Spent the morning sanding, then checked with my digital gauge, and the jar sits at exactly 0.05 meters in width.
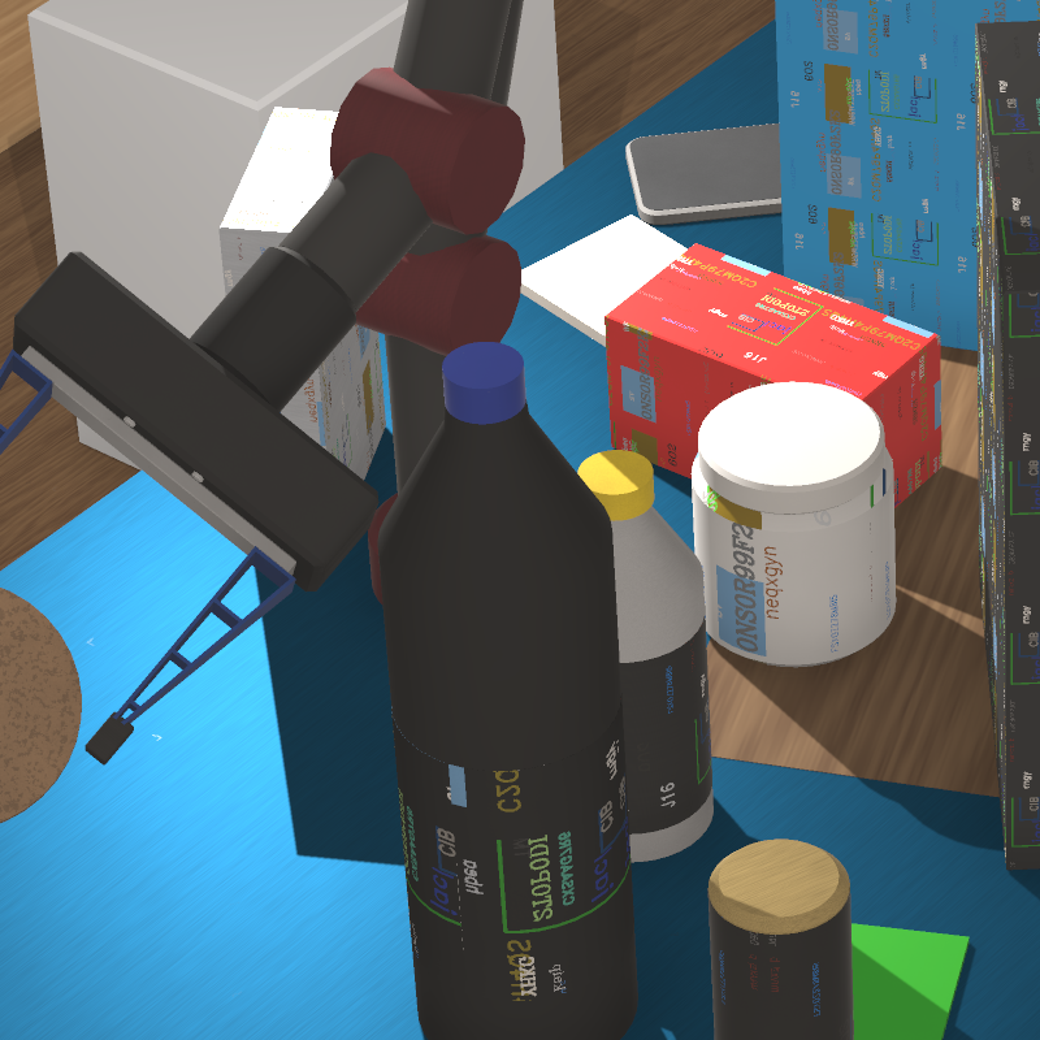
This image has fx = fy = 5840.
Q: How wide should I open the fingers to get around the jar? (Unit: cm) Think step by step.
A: Real size ≈ 5.0 cm, as given
There's nothing to calculate: the width is 5.0 cm.
